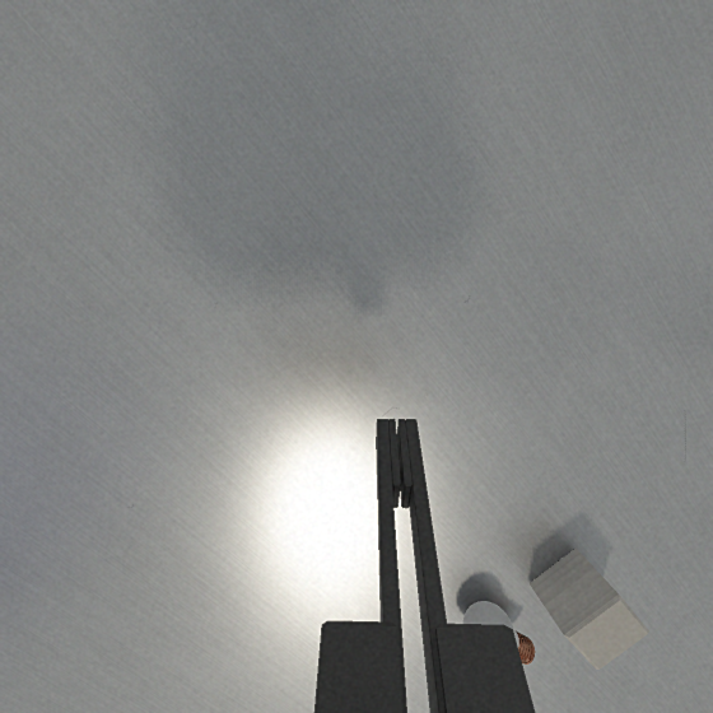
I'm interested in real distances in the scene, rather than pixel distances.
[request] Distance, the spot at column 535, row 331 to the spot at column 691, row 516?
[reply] 14 cm
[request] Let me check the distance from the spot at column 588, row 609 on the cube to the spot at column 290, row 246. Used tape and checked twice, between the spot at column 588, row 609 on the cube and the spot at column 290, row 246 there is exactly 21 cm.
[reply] 21 cm
